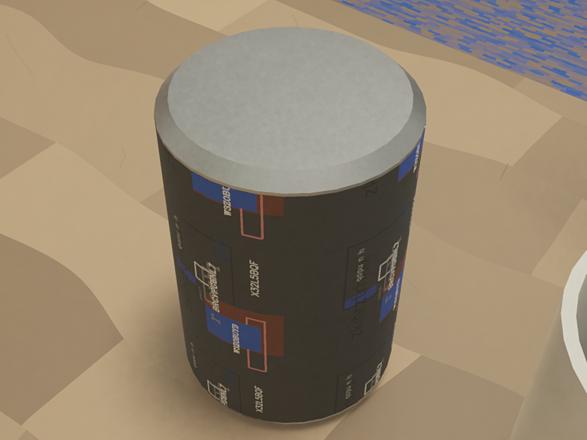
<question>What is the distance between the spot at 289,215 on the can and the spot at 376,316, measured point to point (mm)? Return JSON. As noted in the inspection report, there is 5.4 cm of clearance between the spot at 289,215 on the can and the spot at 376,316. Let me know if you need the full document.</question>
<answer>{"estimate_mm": 54}</answer>
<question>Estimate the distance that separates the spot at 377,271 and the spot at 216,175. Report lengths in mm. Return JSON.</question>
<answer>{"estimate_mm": 52}</answer>
